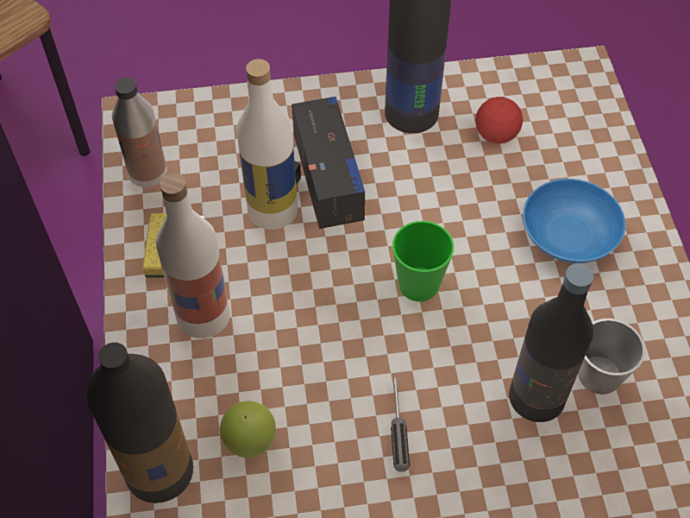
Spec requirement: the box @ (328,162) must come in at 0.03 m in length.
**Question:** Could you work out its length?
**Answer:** 0.2 m.

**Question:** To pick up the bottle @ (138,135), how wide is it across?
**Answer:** 0.06 m.

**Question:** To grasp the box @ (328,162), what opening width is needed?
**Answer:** 0.08 m.

